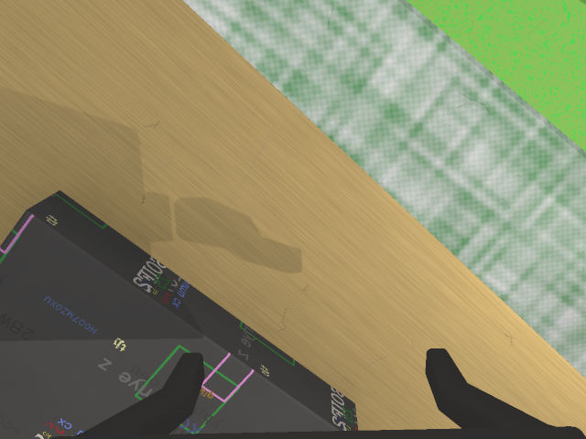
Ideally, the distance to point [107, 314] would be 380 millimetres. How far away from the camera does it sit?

191 millimetres.

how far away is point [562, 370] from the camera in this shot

222 millimetres.

